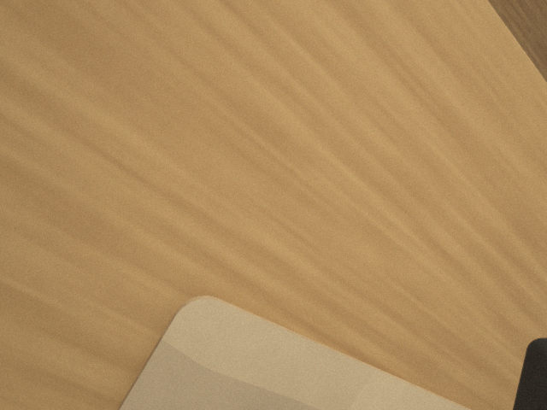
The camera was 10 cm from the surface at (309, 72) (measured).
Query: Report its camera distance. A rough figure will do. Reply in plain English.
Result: The depth is 10 cm.
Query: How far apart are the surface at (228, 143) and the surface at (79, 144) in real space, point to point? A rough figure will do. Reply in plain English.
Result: It comes to 3 cm.
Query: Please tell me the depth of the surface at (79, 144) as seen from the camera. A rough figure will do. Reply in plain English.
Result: 9 cm from the camera.
